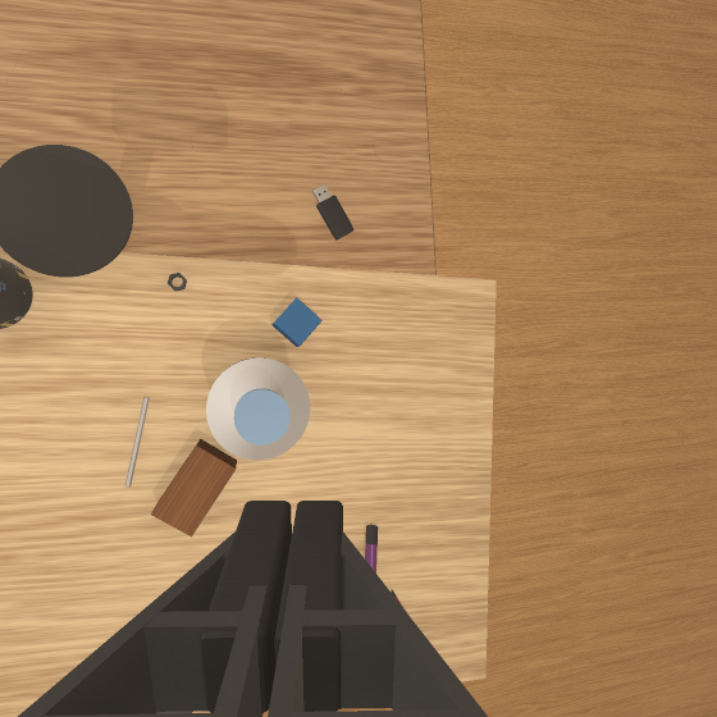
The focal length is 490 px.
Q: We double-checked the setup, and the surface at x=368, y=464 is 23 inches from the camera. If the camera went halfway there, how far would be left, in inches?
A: 11.5
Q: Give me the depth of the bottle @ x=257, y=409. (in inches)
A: 14.1
